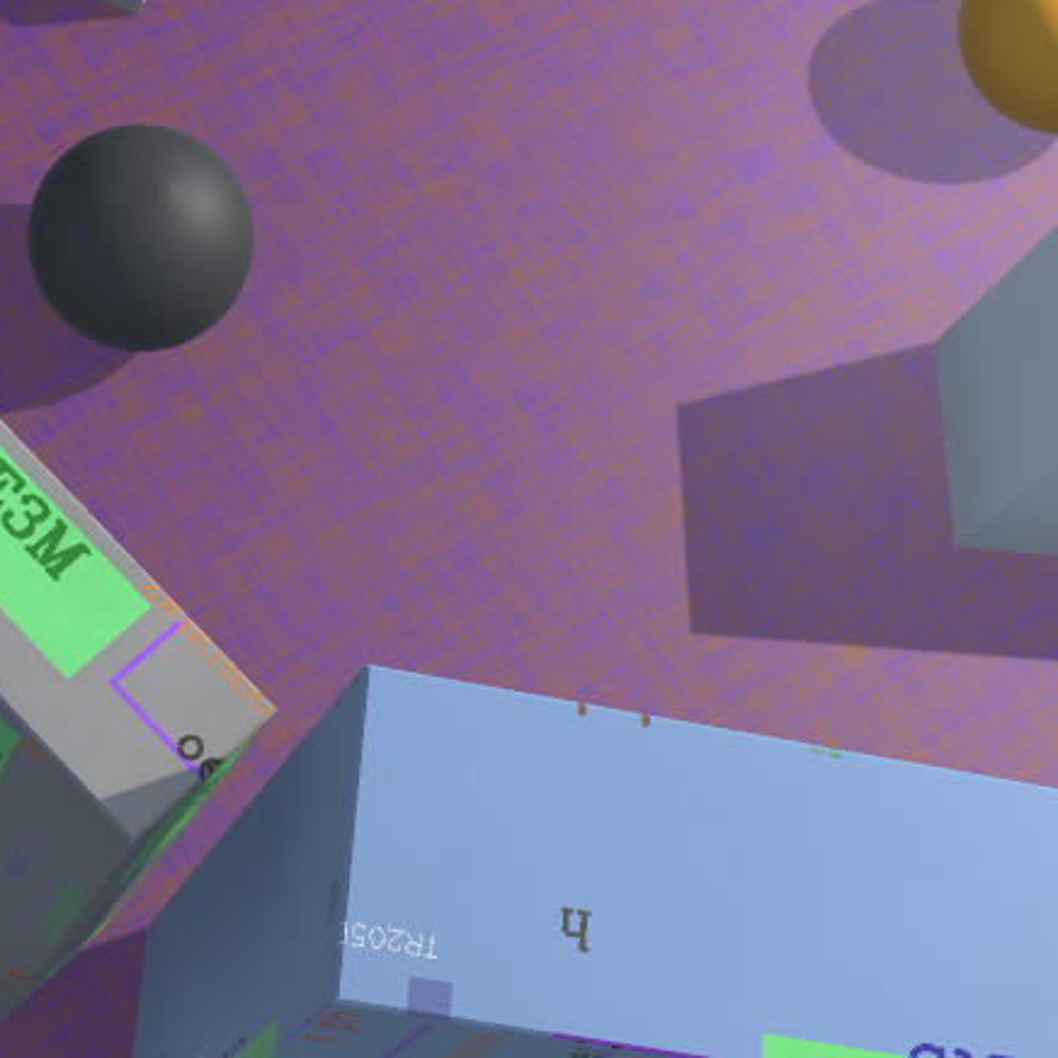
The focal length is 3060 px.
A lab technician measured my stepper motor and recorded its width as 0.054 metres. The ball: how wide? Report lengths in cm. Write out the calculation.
Depth ≈ 74.9 cm
Endpoints: (27, 237), (253, 237)
Apparent span = 253 − 27 = 226 px
Real span = depth × apparent span ÷ focal length = 74.9 × 226 ÷ 3060 = 5.5 cm
